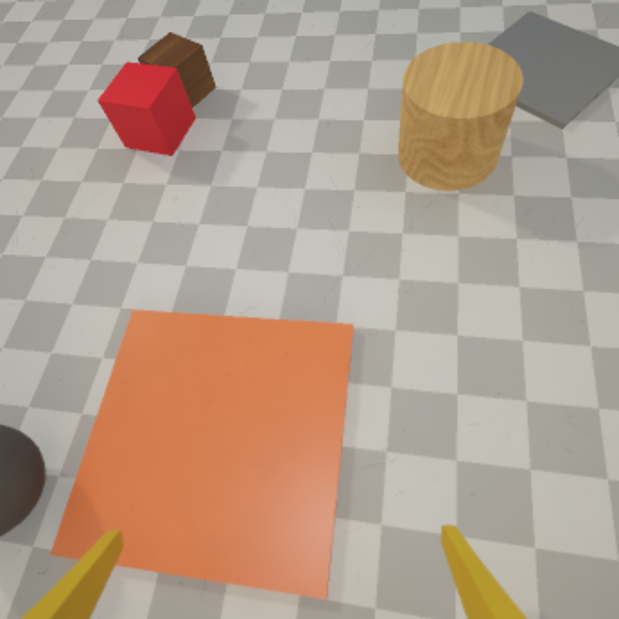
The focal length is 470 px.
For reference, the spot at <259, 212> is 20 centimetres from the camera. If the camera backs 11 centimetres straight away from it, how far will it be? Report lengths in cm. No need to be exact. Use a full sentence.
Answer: That would be 31 centimetres.
